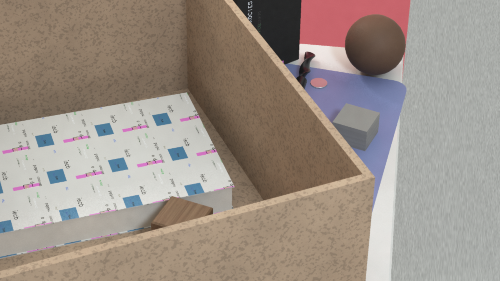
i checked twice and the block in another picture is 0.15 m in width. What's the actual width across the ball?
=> ~0.06 m
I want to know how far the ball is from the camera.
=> ~1.34 m
